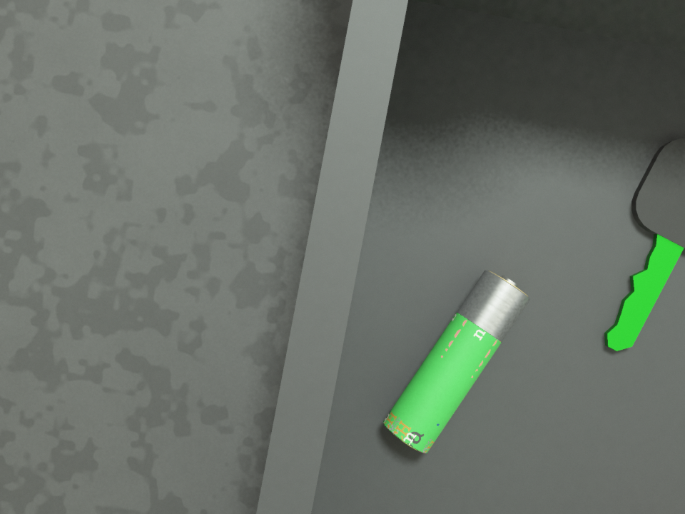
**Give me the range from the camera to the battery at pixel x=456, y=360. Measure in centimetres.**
20.7

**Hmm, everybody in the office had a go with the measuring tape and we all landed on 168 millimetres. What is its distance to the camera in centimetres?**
16.8

